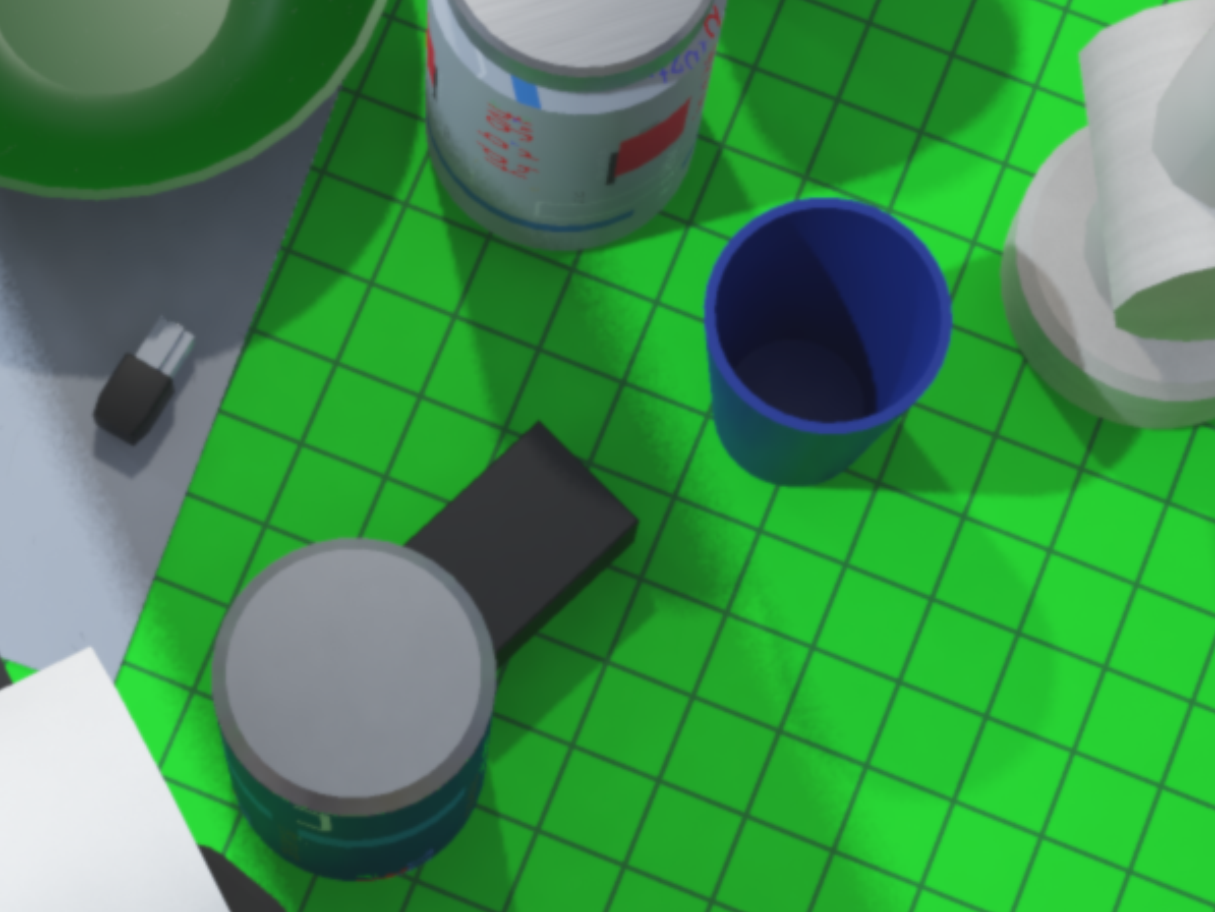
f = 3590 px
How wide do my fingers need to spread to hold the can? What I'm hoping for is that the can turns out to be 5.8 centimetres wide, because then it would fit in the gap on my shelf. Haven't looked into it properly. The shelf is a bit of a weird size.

About 7.1 centimetres

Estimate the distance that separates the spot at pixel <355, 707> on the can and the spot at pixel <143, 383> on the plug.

About 16.3 centimetres

